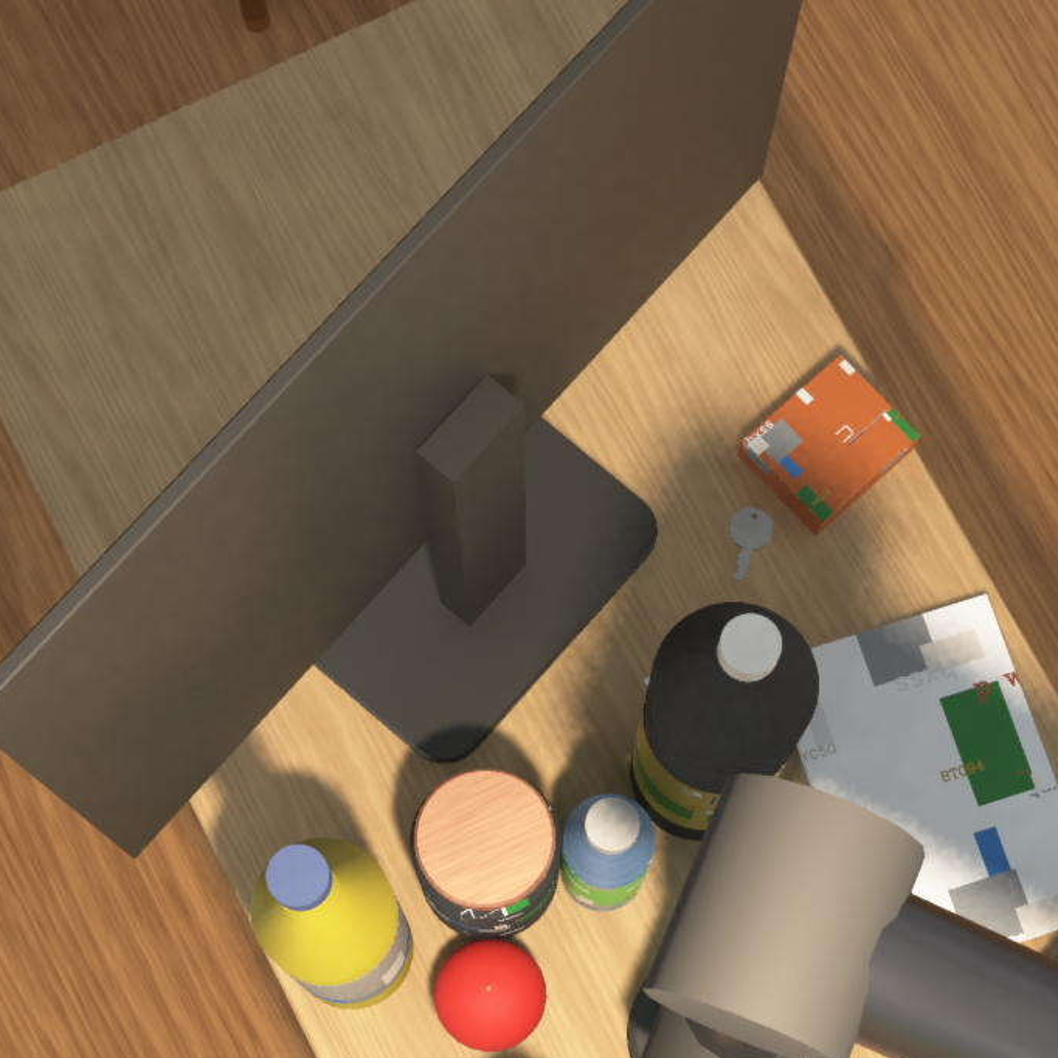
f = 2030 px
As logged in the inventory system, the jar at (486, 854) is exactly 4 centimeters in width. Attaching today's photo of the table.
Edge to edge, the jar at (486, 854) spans 4 centimeters.
